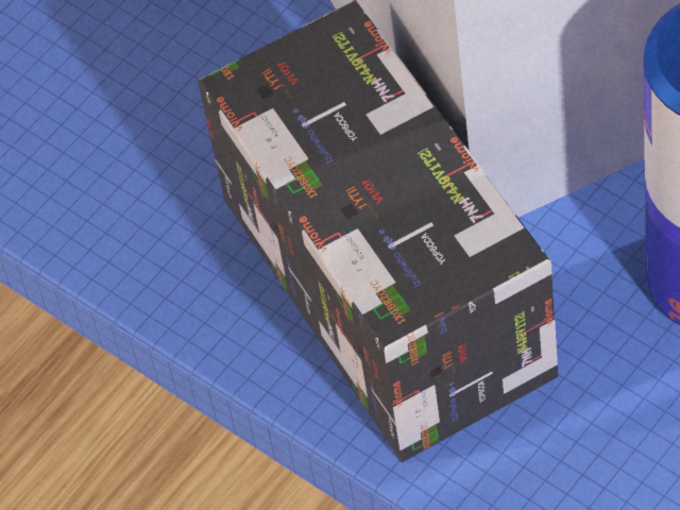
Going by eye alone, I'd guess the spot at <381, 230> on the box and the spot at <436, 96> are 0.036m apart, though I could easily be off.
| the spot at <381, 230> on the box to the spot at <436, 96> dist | 0.073m |
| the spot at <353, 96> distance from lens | 1.001m |
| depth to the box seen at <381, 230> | 0.97m |
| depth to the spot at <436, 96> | 1.023m |
